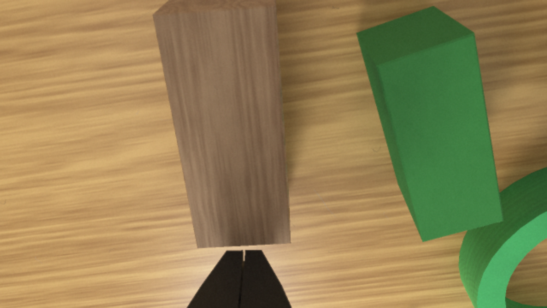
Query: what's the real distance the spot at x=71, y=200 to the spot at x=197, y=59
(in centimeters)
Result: 10.9 cm
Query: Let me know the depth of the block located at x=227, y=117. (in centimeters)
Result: 15.3 cm
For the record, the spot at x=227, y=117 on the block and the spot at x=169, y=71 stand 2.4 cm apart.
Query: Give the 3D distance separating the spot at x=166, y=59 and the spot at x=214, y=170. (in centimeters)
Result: 4.3 cm
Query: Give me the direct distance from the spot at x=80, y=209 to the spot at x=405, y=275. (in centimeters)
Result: 16.2 cm
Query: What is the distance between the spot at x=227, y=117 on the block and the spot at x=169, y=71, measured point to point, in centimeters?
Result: 2.4 cm
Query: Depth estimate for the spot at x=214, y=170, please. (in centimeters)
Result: 16.6 cm
